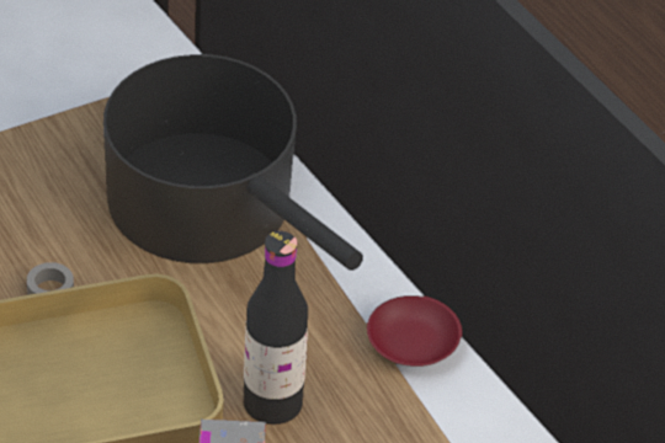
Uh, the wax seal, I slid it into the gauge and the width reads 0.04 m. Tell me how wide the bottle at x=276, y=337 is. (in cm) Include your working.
Distance ≈ 272.1 cm
Opposite edges: (247, 326), (307, 329)
Size in pixels = sqrt((307 - 247)^2 + (329 - 326)^2) = 60 px
Focal length ≈ 2830 px
Real size = distance * size in pixels / focal length = 272.1 * 60 / 2830 = 5.8 cm
